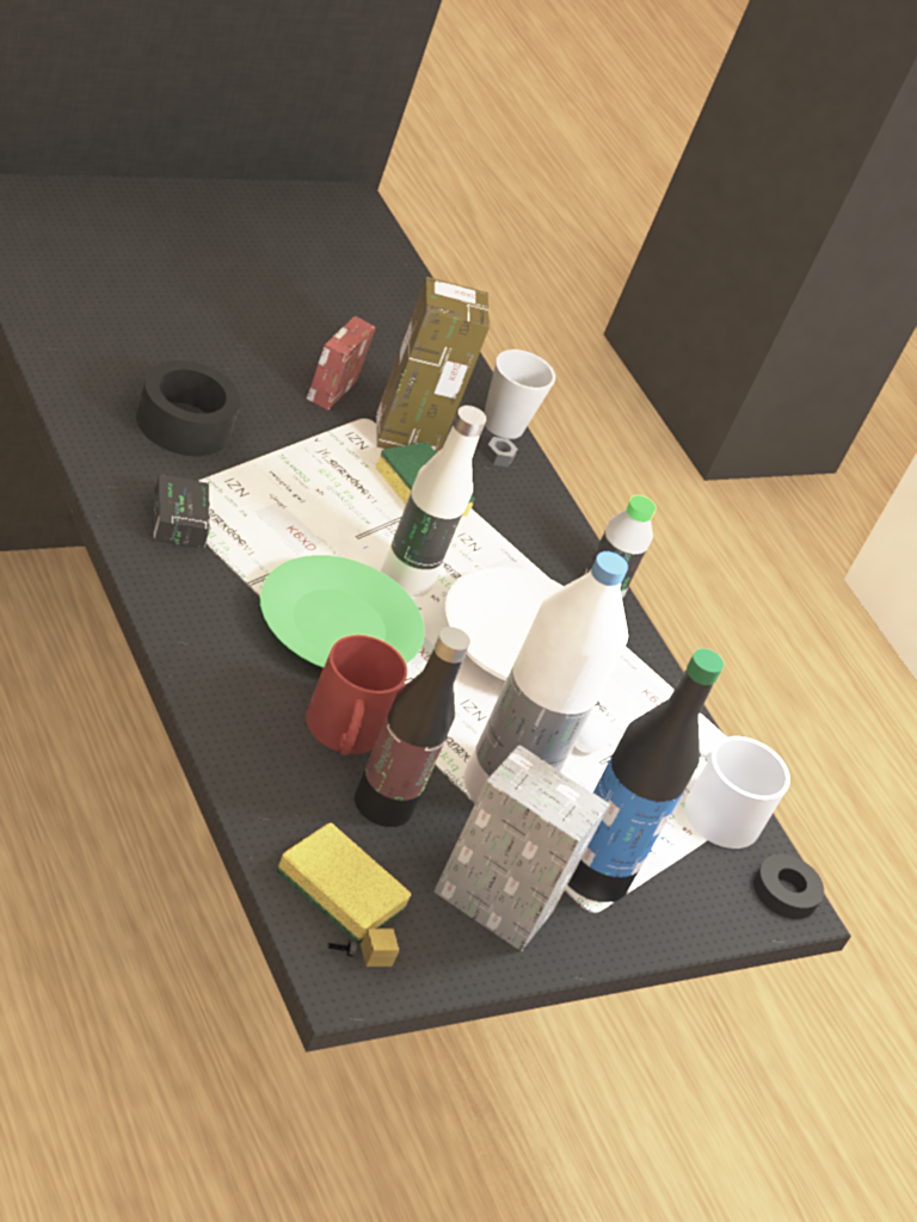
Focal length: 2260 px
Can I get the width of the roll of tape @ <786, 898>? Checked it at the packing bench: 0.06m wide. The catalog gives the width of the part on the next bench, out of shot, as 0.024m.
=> 0.06m
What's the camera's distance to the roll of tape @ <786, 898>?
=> 2.01m
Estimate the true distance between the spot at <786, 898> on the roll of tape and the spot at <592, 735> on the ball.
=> 0.23m
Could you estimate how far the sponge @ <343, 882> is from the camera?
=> 1.86m
